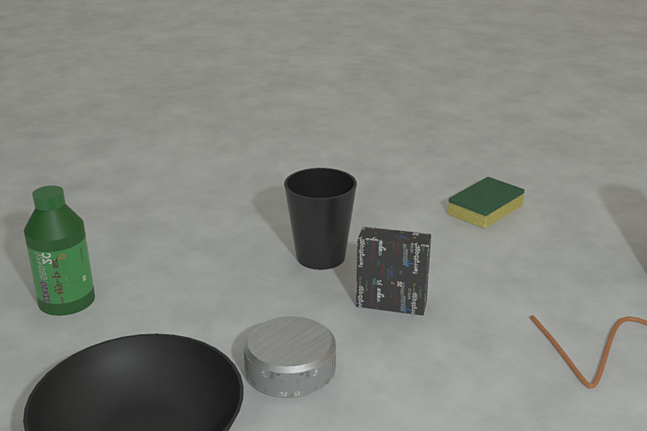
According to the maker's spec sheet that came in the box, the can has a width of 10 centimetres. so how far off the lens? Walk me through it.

Physical size = 10.0 cm, as given
Opposite edges: (244, 359), (335, 354)
Apparent size = √((335 − 244)² + (359 − 354)²) = 91 px
Focal length ≈ 840 px
Depth = focal length × physical size ÷ apparent size = 840 × 10.0 ÷ 91 = 92.3 cm
